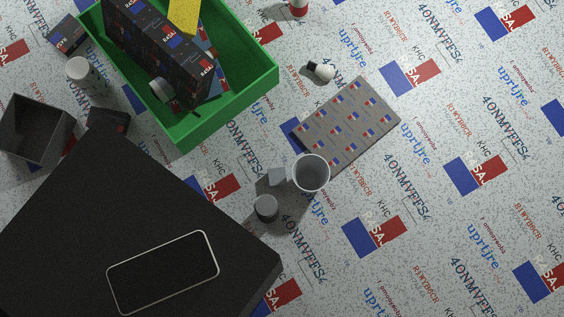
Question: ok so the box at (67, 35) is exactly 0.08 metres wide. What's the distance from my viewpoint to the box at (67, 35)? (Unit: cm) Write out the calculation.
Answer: Actual size ≈ 8.0 cm (as stated)
Opposite edges: (56, 47), (80, 23)
Size in the image = √((80 - 56)² + (47 - 23)²) = 34 px
Focal length ≈ 580 px
Depth = focal length · actual size / size in the image = 580 · 8.0 / 34 = 136.5 cm
